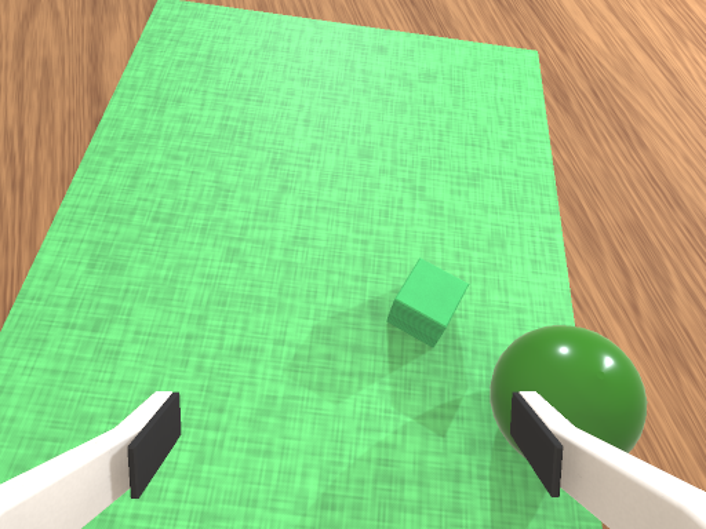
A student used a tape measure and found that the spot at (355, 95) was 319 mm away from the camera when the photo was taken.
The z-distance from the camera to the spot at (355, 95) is 319 mm.
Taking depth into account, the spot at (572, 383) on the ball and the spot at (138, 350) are 179 mm apart.
